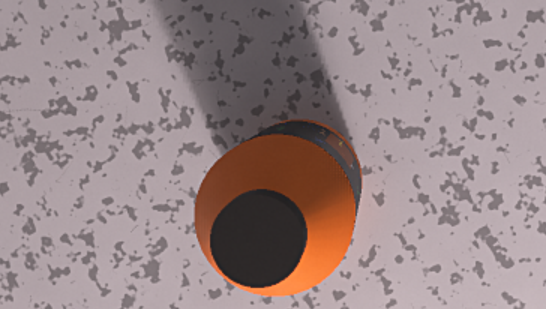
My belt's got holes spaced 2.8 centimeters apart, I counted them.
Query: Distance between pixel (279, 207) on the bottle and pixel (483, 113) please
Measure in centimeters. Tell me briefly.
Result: Around 16.6 centimeters, point to point.
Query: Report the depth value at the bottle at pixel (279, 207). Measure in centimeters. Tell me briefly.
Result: 29.9 centimeters, roughly.
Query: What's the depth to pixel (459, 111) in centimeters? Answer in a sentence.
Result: The camera is 43.2 centimeters from pixel (459, 111).
